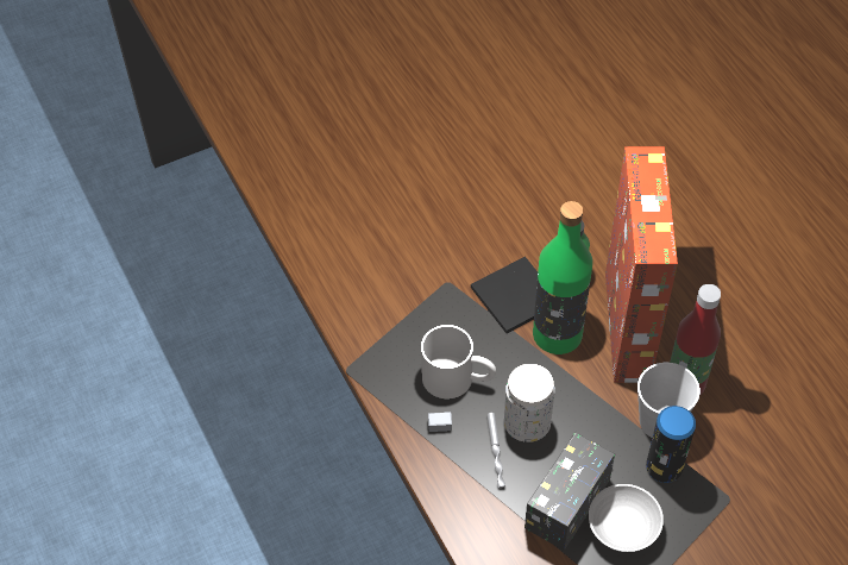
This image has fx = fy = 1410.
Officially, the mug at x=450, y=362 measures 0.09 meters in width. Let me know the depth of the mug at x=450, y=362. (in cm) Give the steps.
True size = 9.0 cm (your figure)
Endpoints: (422, 374), (473, 348)
Apparent size = √((473 - 422)² + (374 - 348)²) = 57 px
Distance = focal length · true size / apparent size = 1410 · 9.0 / 57 = 222.6 cm
